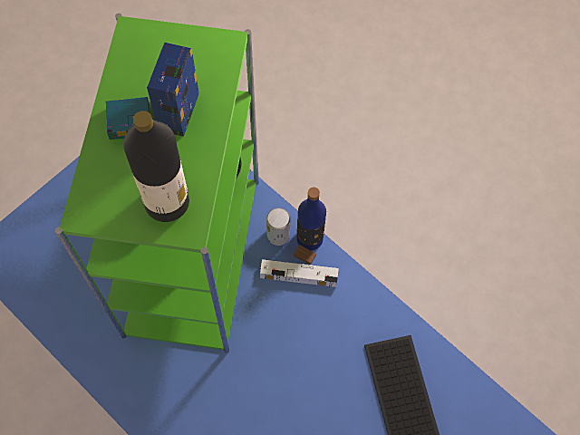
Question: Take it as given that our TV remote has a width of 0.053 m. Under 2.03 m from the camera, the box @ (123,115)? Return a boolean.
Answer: true

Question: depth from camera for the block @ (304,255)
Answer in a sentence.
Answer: Its depth is about 2.33 m.

